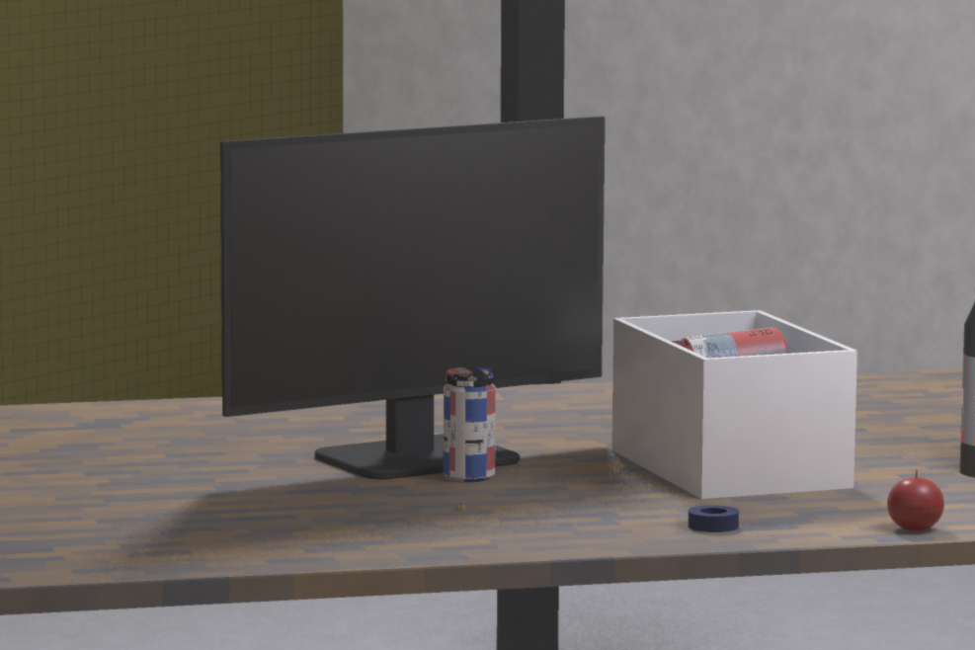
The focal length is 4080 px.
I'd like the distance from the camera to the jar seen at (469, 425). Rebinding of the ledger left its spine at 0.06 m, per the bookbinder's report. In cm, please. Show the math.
Real size ≈ 6.1 cm
Opposite edges: (444, 424), (494, 424)
Size in the image = 494 - 444 = 50 px
Depth = focal length · real size / size in the image = 4080 · 6.1 / 50 = 497.8 cm
